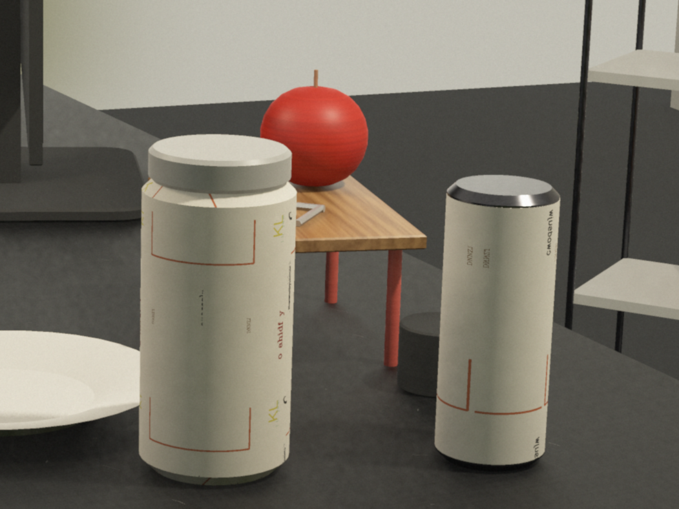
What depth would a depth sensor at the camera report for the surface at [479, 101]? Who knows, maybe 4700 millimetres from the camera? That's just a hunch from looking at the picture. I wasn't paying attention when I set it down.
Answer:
6310 millimetres.
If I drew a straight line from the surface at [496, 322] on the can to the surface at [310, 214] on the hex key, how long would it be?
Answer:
204 millimetres.
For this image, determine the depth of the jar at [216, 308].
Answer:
928 millimetres.
